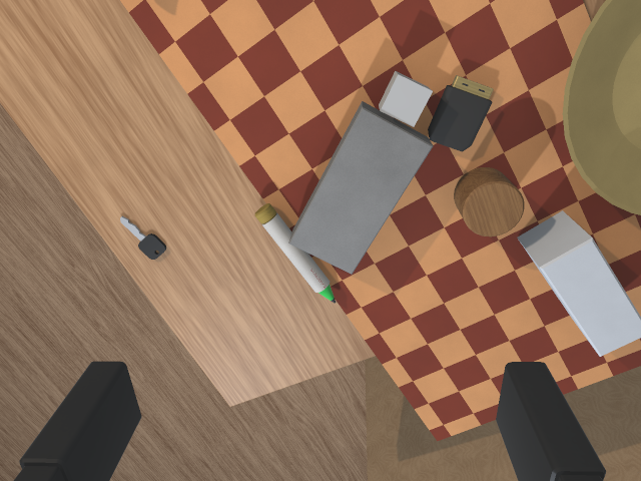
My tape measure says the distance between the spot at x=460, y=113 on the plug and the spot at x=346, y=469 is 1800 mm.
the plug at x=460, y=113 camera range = 360 mm.
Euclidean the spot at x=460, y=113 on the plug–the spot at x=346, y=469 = 1800 mm.
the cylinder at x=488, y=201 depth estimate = 357 mm.
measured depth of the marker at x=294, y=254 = 416 mm.
